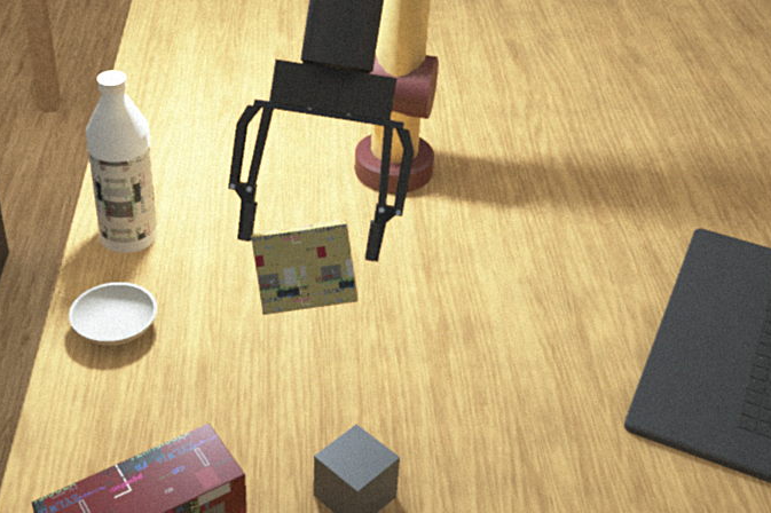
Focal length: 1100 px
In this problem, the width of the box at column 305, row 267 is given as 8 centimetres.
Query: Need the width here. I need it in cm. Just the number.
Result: 8
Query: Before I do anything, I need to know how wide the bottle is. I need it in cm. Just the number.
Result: 6
